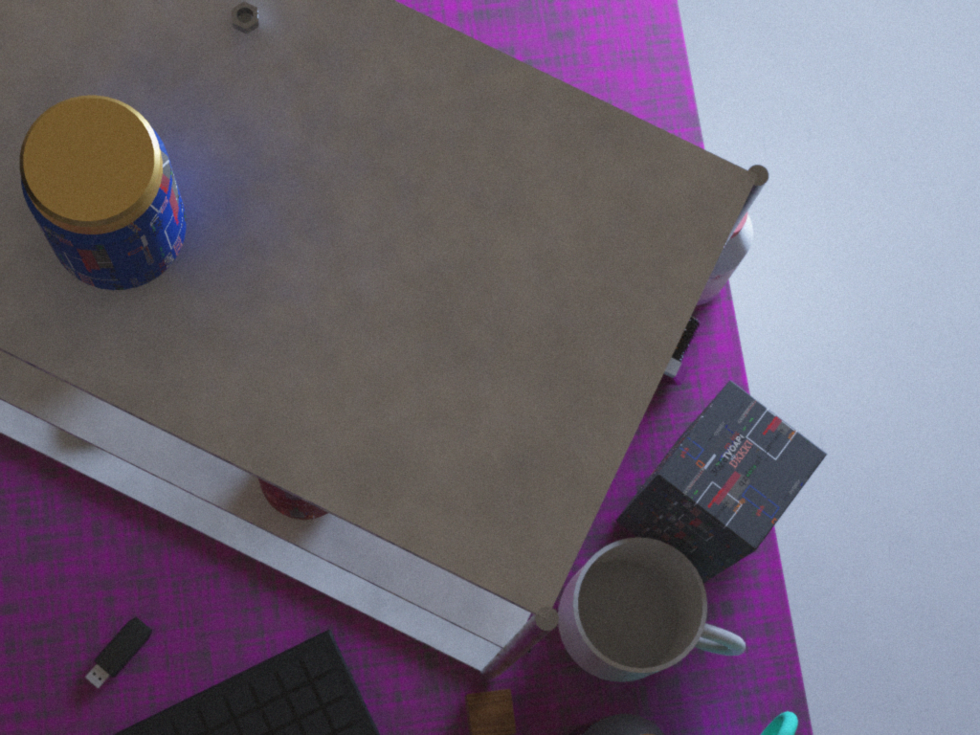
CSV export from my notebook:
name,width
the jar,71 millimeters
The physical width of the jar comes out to 71 millimeters.
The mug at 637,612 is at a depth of 1443 millimeters.
